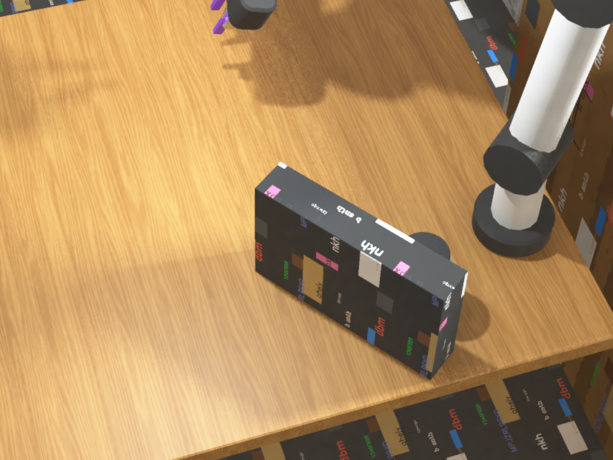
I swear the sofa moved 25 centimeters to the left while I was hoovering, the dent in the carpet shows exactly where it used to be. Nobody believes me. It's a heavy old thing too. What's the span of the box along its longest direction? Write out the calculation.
Depth ~ 179.7 cm
Endpoints: (255, 205), (456, 330)
Size in the image = sqrt((456 - 255)**2 + (330 - 205)**2) = 237 px
Focal length ~ 1440 px
Actual size = depth * size in the image / focal length = 179.7 * 237 / 1440 = 29.6 cm
